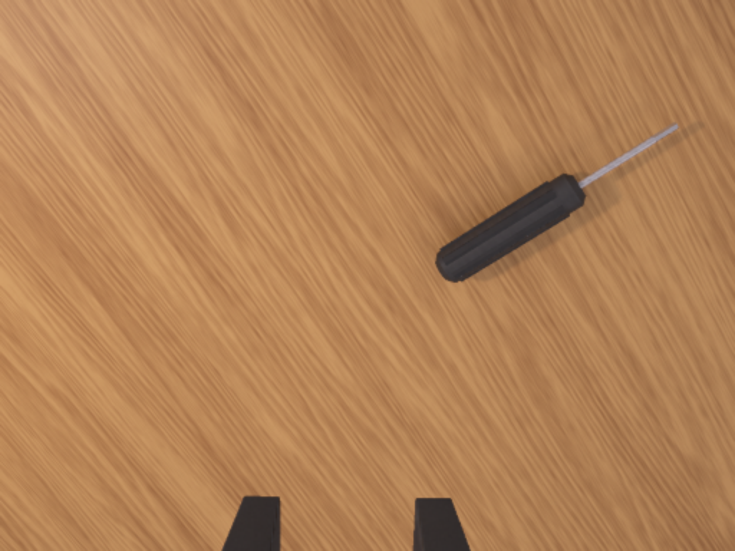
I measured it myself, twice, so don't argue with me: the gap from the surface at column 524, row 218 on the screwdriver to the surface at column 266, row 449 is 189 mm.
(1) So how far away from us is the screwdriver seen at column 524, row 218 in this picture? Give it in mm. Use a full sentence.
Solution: Along the camera's viewing axis, the screwdriver seen at column 524, row 218 is 299 mm out.
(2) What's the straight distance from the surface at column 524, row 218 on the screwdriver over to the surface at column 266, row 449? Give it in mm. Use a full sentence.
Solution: The segment joining the surface at column 524, row 218 on the screwdriver and the surface at column 266, row 449 has a length of 189 mm.
